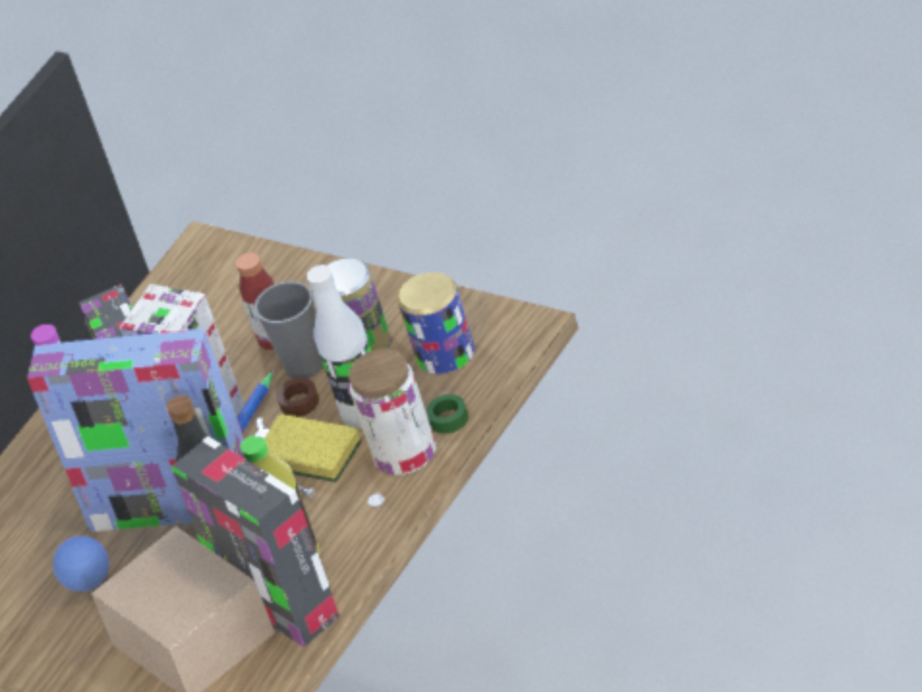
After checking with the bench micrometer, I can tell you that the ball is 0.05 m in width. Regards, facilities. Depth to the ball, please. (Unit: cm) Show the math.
Actual span ≈ 5.0 cm, as given
Opposite edges: (53, 563), (107, 563)
Span in the image = 107 − 53 = 54 px
Focal length ≈ 4100 px
Depth = focal length × actual span ÷ span in the image = 4100 × 5.0 ÷ 54 = 379.6 cm
